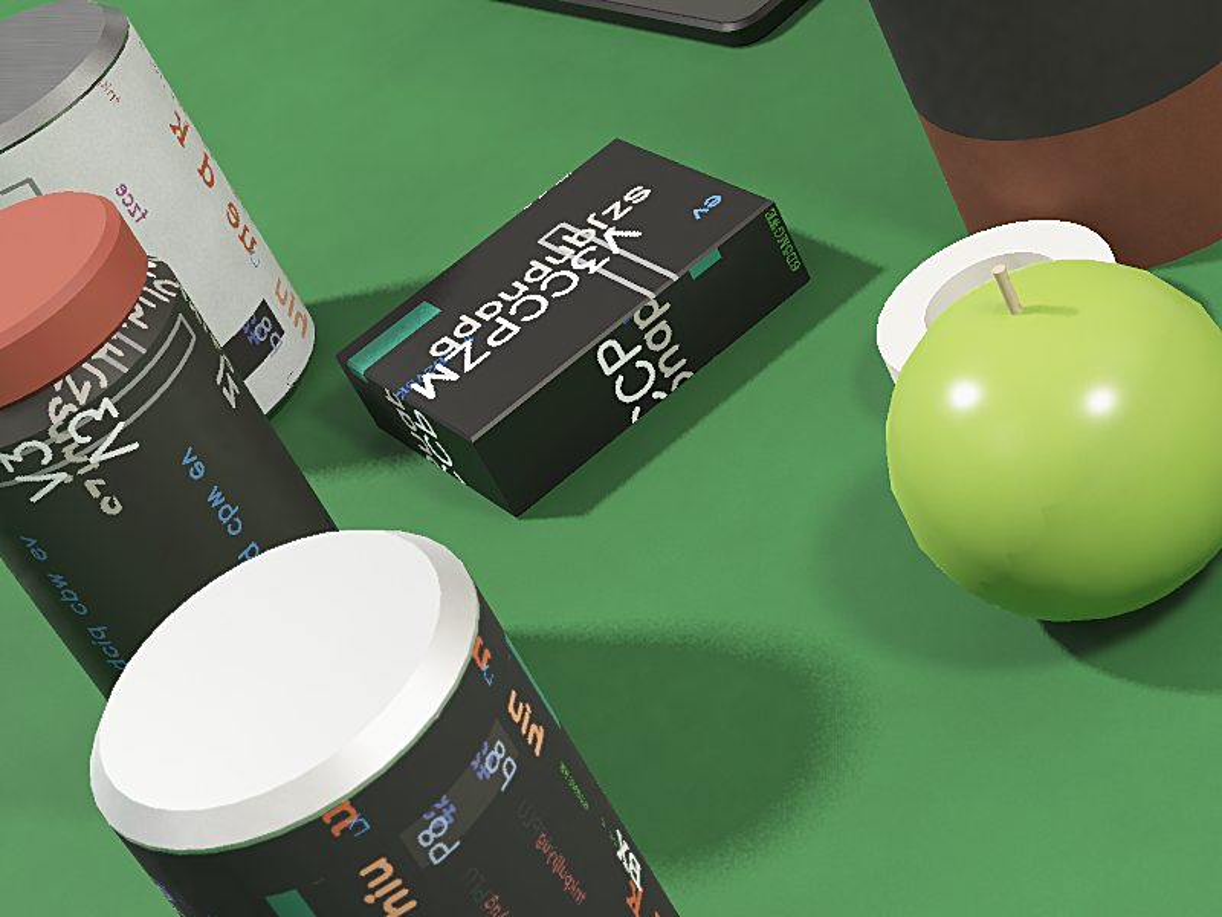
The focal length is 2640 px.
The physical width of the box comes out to 10 centimeters.
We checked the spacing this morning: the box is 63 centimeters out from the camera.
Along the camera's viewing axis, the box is 63 centimeters out.
